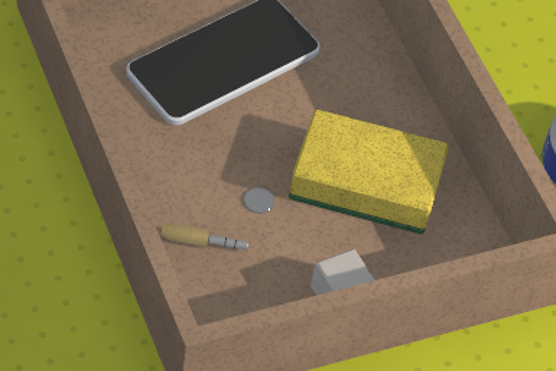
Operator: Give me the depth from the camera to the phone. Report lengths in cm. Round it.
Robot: Somewhere near 146 cm.
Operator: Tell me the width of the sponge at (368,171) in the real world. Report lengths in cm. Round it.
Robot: My estimate is 7 cm.
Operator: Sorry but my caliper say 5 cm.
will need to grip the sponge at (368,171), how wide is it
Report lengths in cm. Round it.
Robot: 5 cm wide.
